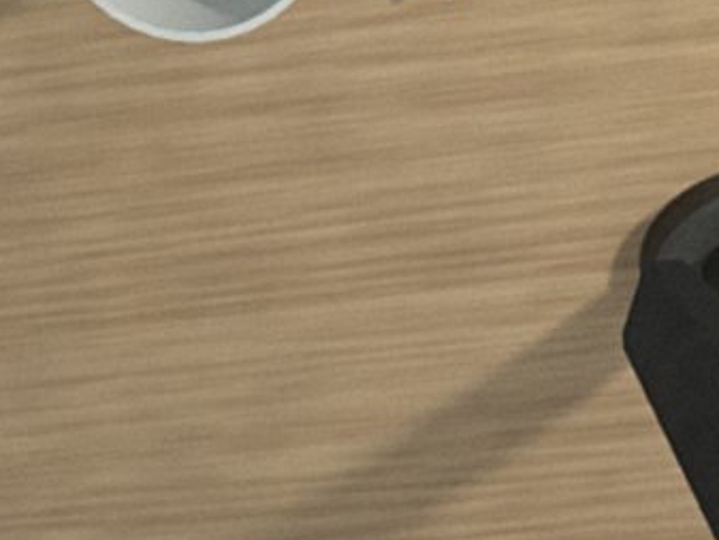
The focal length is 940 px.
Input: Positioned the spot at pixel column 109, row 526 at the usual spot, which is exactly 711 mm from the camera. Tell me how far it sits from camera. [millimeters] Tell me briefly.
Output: 711 mm, as you mentioned.
